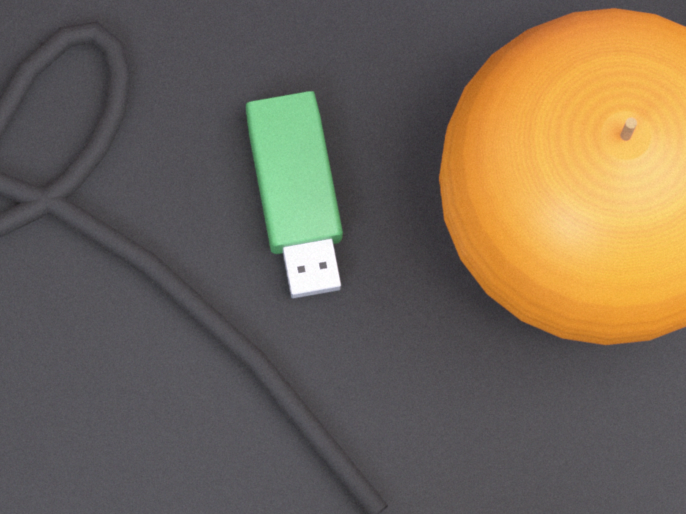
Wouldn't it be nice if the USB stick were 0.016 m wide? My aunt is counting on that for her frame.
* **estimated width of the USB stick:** 0.018 m.
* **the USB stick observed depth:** 0.757 m.
